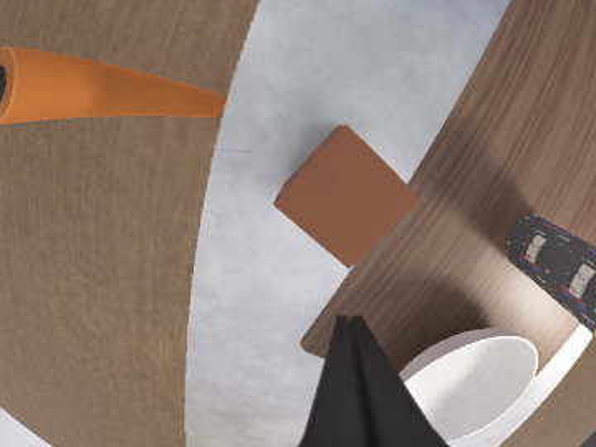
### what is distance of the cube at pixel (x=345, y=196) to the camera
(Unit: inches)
Roughly 6.4 inches.

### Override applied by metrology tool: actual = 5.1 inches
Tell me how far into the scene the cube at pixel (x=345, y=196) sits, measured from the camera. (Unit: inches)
5.1 inches.

